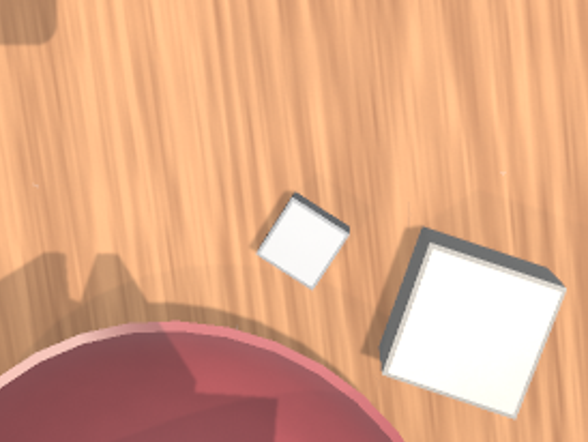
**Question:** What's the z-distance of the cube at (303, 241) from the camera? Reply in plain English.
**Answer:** Looks like 38.4 centimeters.

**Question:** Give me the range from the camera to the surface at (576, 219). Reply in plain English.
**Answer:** It's about 40.1 centimeters away.

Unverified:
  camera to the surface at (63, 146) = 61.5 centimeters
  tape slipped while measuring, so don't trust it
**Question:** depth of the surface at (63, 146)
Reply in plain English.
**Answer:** I'd estimate 40.5 centimeters.

